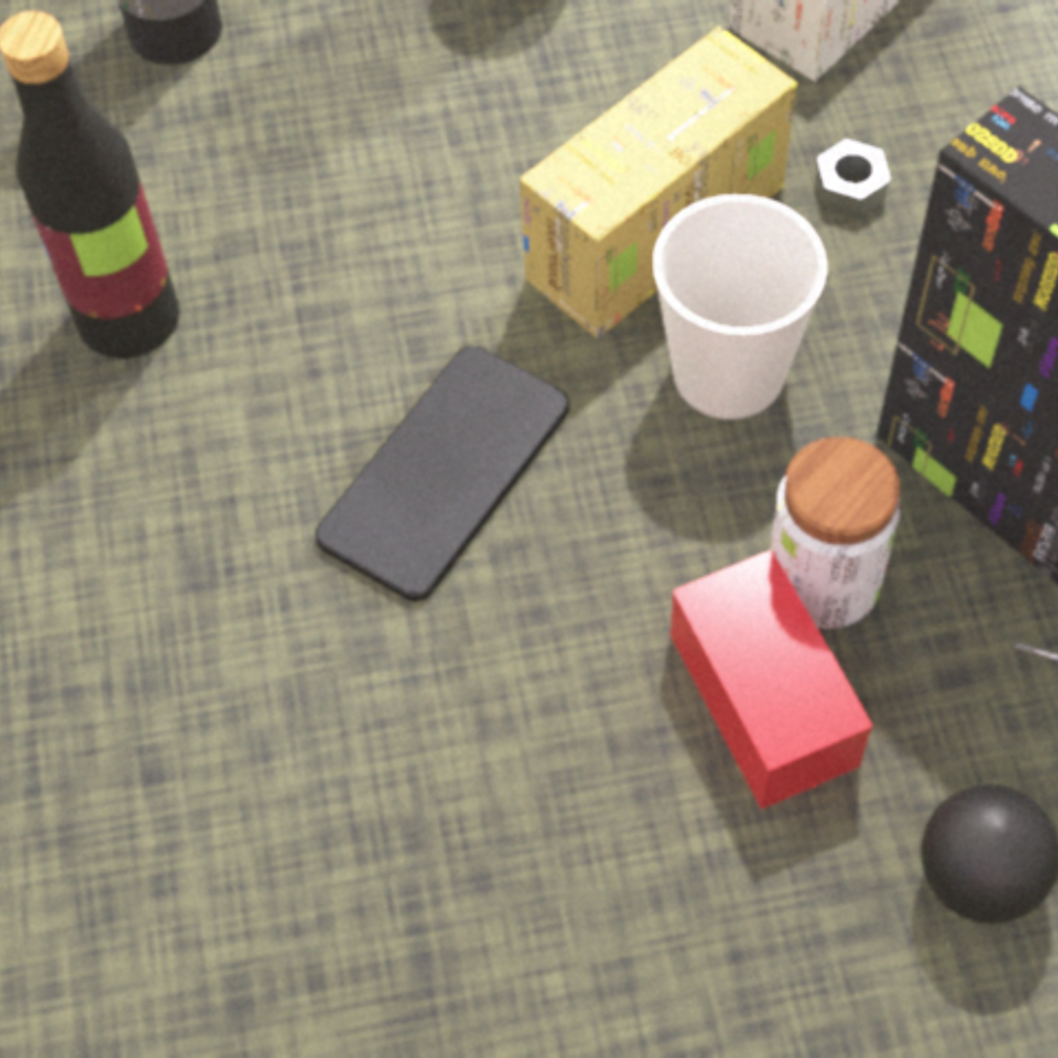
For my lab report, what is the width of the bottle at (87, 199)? 2.3 in
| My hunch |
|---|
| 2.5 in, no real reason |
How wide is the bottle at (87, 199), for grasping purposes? 2.3 in
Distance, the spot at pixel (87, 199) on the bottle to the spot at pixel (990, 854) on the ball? 21.9 in
